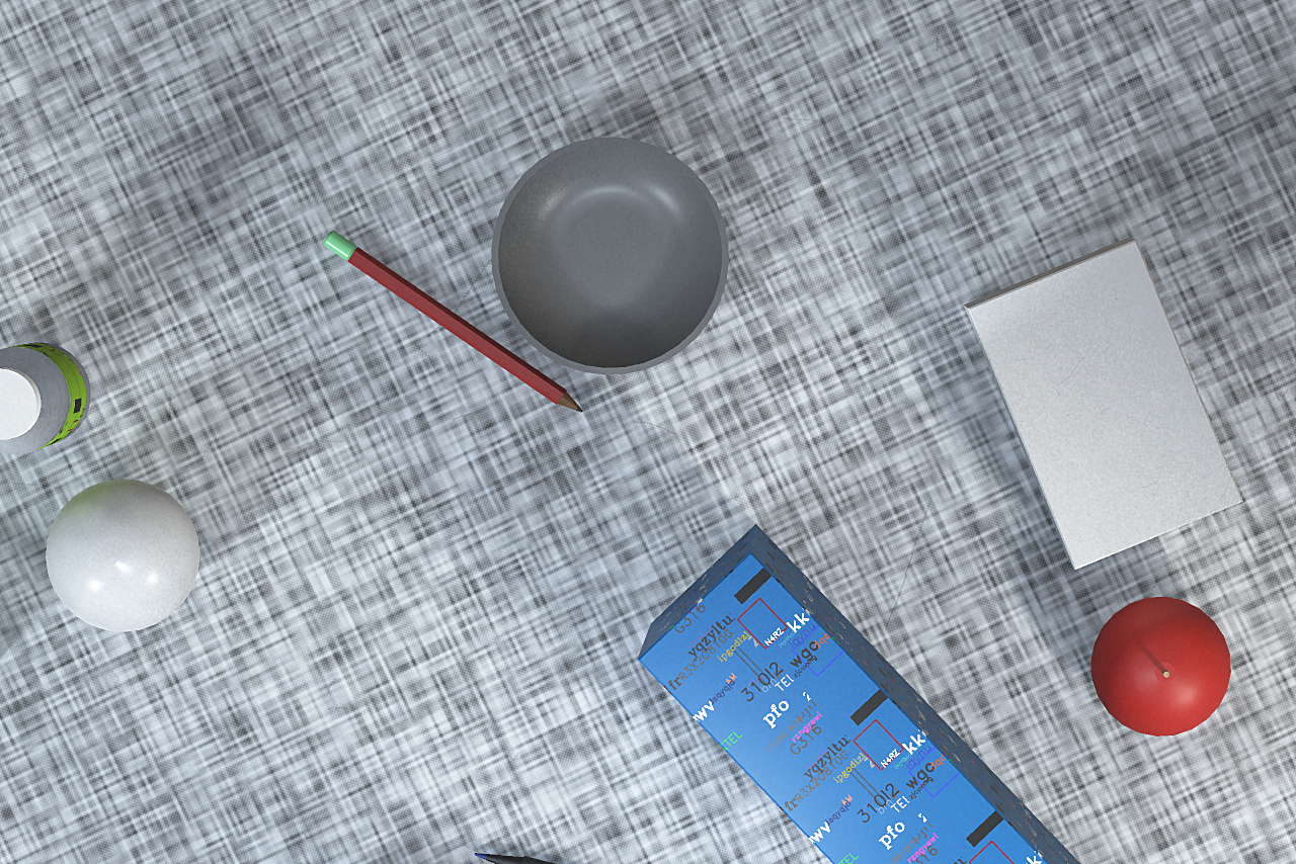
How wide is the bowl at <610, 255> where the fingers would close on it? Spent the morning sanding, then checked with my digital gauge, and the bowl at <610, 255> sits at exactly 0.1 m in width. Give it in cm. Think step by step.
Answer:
True size ≈ 10.0 cm (as stated)
No estimate is needed, so the answer is 10.0 cm.
